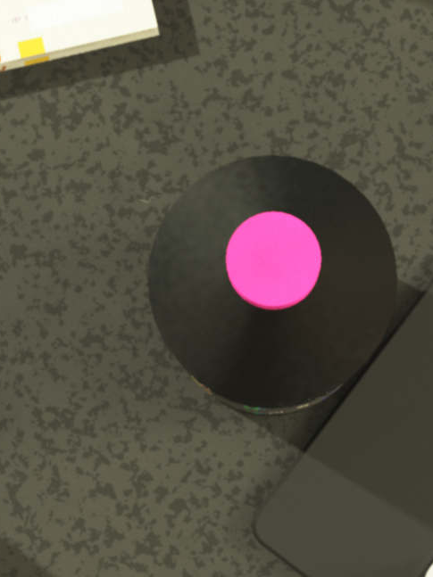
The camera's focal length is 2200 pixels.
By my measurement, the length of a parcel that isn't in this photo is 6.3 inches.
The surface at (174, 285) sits 29.7 inches from the camera.
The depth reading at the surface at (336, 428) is 39.1 inches.
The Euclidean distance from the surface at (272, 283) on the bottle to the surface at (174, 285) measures 2.7 inches.
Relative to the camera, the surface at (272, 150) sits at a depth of 39.8 inches.
